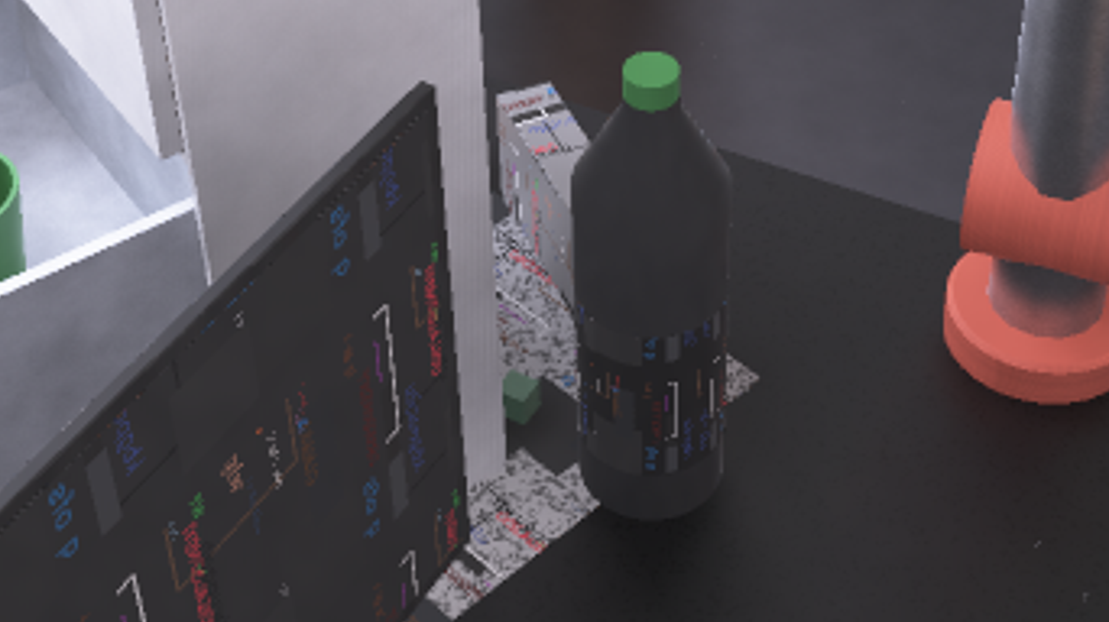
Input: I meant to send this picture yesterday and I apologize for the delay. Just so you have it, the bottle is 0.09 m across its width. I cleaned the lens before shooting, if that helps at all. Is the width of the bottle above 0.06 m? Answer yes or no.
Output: Yes
